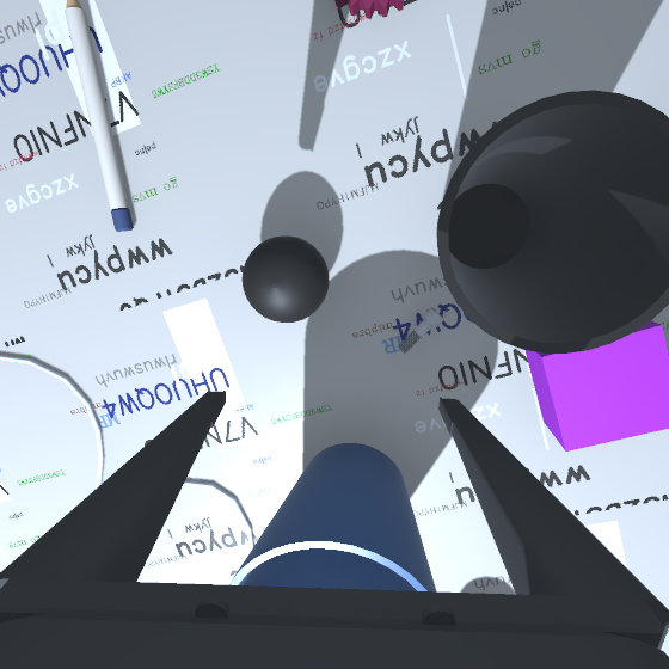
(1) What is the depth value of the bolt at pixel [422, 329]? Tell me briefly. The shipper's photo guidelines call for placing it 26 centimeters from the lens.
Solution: The bolt at pixel [422, 329] sits about 23.1 centimeters away.
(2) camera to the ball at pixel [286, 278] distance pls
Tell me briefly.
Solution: Roughly 19.8 centimeters from the viewpoint.
